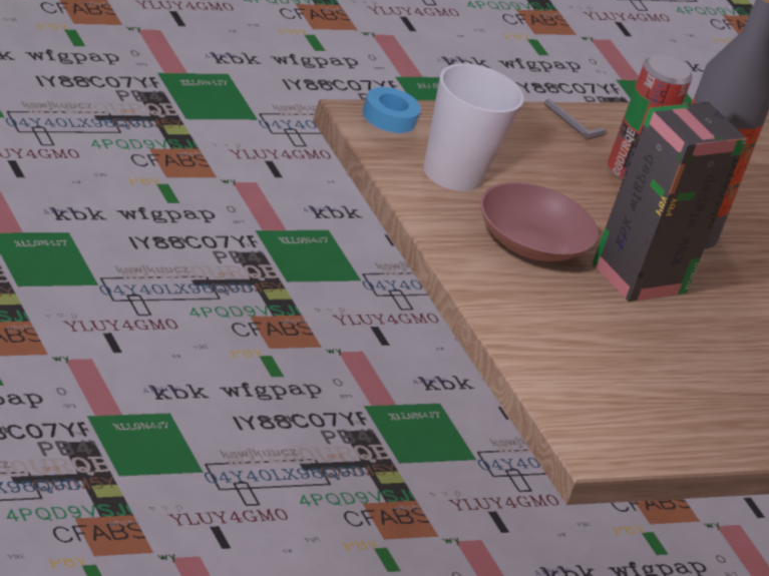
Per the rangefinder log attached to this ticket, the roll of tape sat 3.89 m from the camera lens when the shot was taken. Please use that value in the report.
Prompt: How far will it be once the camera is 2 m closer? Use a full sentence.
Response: That comes to 1.89 m.

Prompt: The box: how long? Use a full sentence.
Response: The true length of the box, not its pixel size, is 0.21 m.

